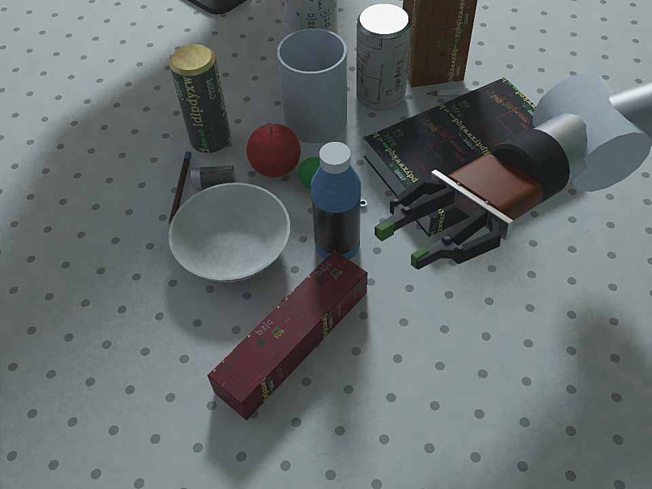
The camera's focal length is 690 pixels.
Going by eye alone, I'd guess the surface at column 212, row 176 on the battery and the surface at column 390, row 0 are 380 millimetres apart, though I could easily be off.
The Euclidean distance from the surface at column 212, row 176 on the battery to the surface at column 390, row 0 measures 438 millimetres.
